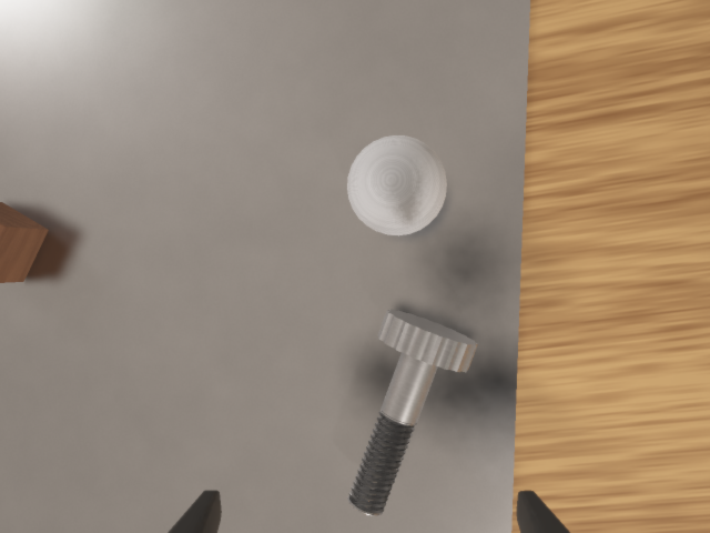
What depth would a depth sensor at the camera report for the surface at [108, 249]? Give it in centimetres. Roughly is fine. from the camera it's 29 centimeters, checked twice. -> 29
